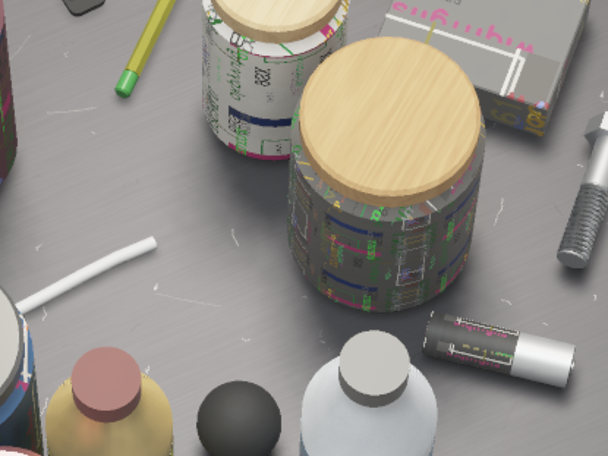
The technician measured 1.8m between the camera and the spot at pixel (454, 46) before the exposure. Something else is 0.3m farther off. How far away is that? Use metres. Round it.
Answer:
2.1m
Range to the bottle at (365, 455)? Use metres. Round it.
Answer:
1.6m
